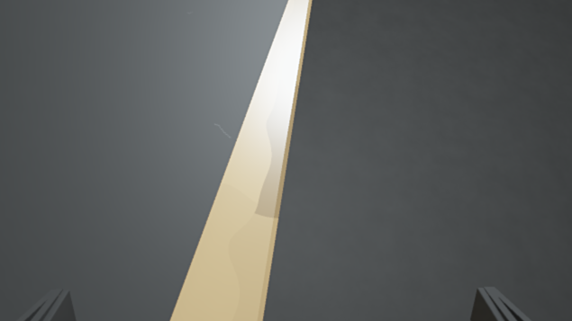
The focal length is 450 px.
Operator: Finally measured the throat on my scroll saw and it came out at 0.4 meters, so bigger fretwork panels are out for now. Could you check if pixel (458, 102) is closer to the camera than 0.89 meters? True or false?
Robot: false
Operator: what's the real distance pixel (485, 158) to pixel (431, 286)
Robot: around 0.37 meters
